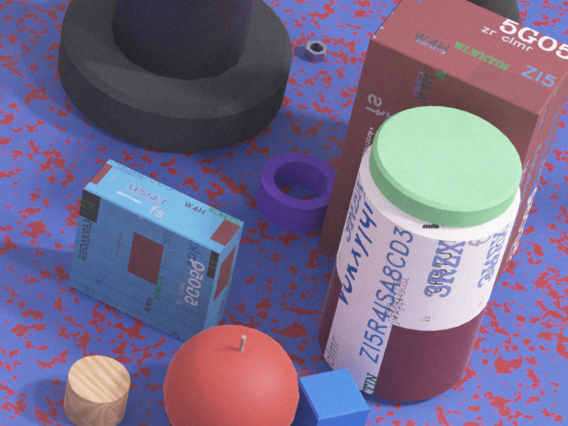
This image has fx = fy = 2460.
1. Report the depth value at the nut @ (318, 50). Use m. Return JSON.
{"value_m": 1.55}
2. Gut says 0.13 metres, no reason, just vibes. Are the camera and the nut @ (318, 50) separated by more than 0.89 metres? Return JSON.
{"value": true}
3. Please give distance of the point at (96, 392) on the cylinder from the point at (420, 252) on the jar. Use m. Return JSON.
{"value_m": 0.18}
